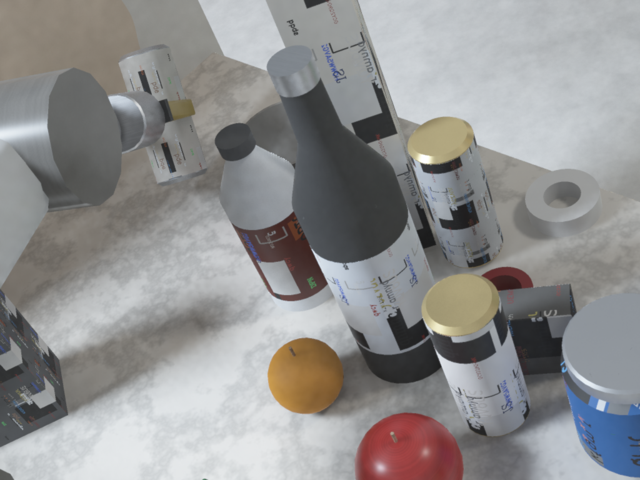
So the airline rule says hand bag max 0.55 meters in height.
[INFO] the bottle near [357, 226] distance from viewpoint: 0.69 meters.
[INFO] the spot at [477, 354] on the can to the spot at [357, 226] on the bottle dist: 0.12 meters.
